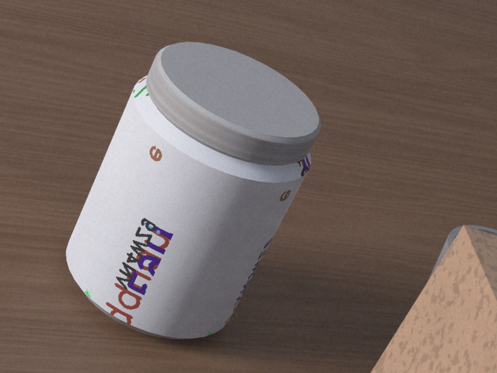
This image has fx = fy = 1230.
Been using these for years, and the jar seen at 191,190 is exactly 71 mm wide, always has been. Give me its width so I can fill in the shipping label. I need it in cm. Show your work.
Physical size = 7.1 cm, as given
So the width is 7.1 cm.
